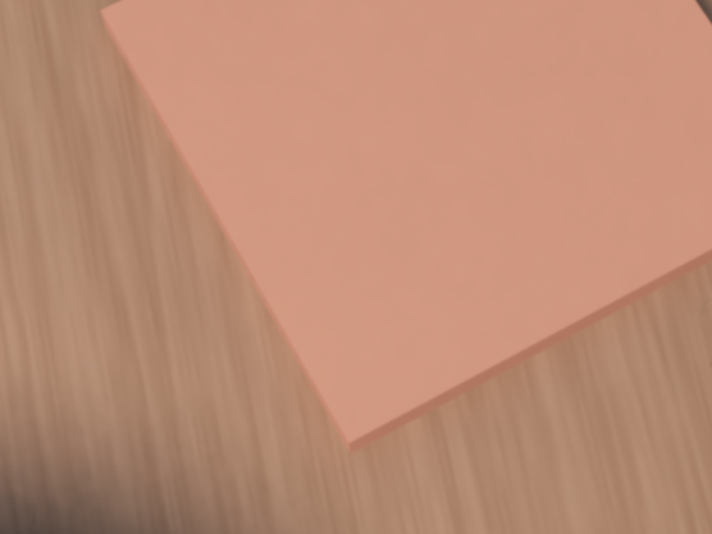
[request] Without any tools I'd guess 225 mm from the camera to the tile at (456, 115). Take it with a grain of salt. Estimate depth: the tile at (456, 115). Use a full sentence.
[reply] The tile at (456, 115) has a depth from the camera of 382 mm.
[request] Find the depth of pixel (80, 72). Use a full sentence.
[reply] Pixel (80, 72) is at a depth of 394 mm.
